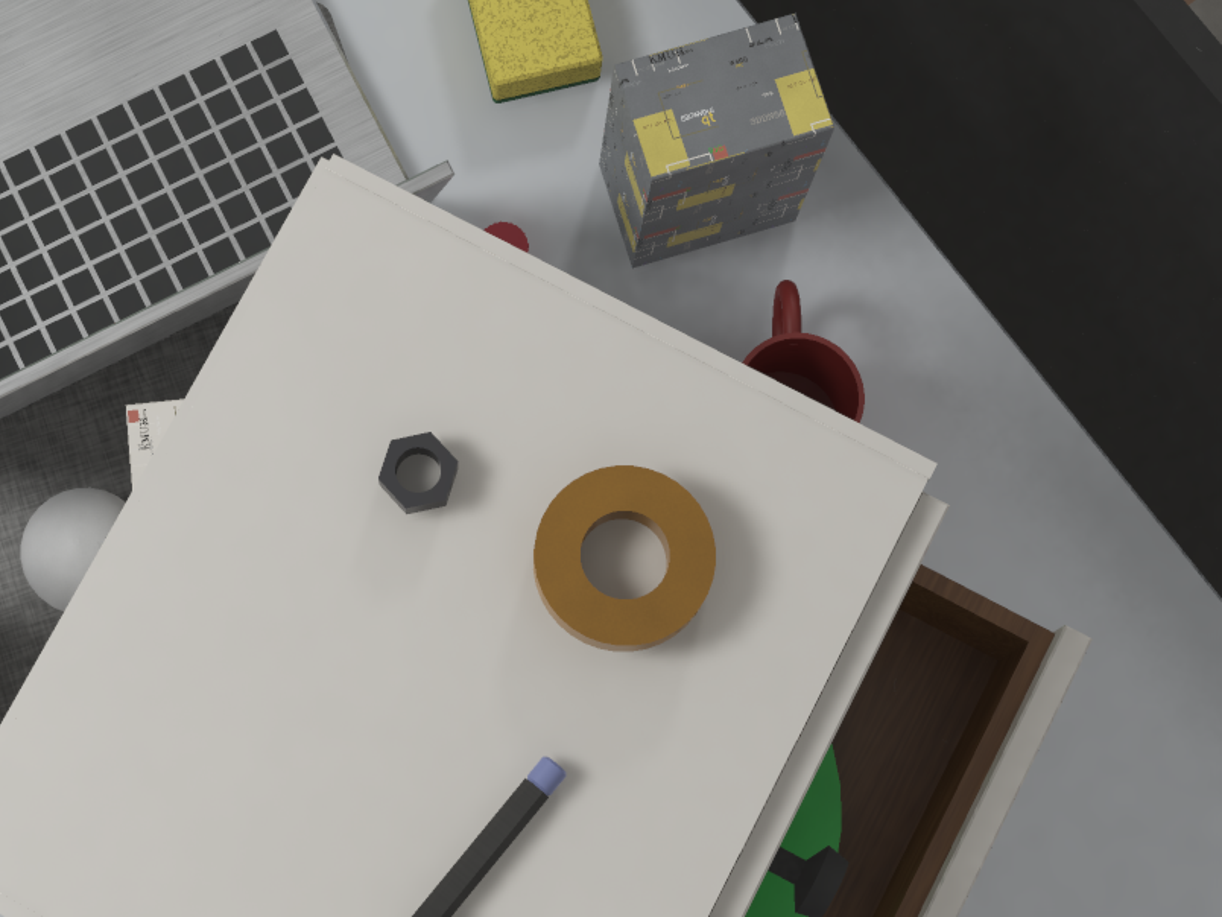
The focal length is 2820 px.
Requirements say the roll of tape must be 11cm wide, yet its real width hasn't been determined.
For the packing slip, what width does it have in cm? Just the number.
6.4

